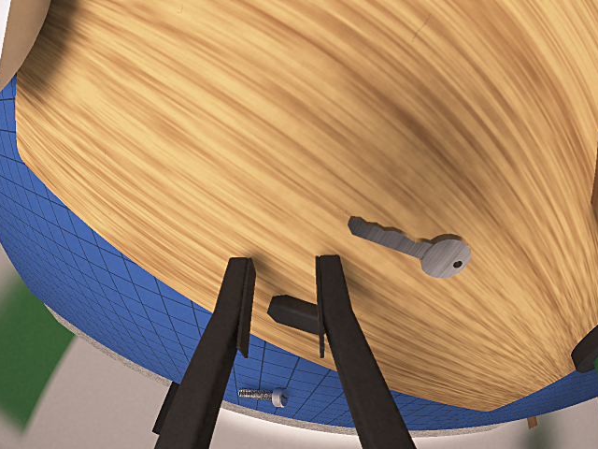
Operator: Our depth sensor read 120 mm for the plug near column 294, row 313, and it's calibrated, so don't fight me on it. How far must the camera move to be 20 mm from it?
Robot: 100 mm.
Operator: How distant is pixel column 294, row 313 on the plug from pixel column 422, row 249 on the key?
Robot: About 65 mm.
